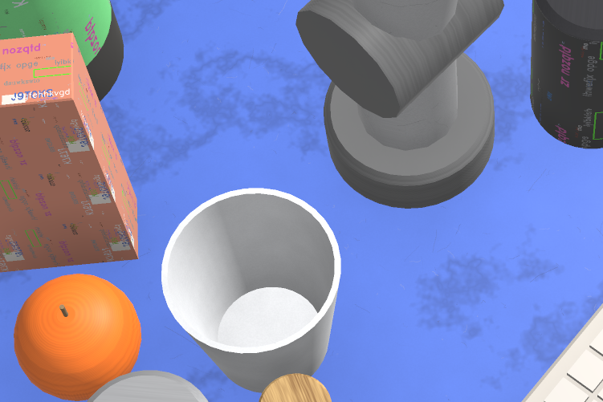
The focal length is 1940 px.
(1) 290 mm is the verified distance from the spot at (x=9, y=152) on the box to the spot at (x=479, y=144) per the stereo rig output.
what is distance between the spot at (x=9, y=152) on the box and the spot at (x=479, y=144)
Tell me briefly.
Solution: 290 mm, going by the figure you gave.
